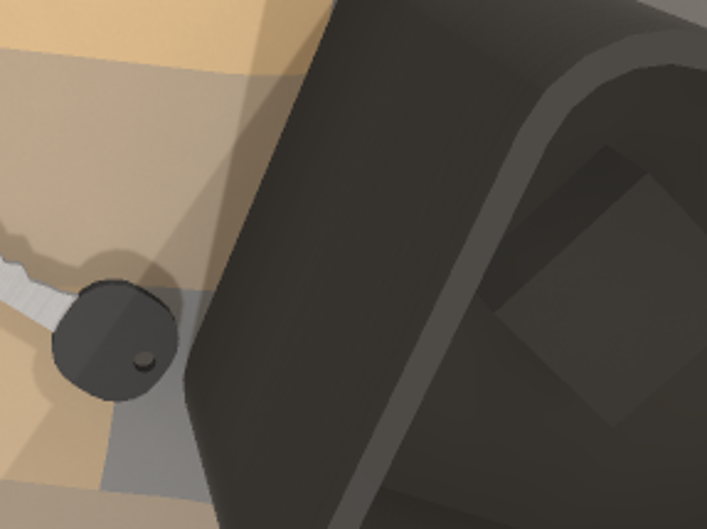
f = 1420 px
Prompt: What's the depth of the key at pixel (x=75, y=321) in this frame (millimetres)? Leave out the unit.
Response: 244

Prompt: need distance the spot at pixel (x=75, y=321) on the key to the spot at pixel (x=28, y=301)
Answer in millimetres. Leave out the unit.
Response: 9

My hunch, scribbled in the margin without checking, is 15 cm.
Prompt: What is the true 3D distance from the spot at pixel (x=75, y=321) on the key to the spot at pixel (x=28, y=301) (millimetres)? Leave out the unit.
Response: 9

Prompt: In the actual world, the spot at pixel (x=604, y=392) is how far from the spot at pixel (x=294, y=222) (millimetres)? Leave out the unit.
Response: 66

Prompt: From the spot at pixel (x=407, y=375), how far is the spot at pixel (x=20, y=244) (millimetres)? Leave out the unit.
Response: 100

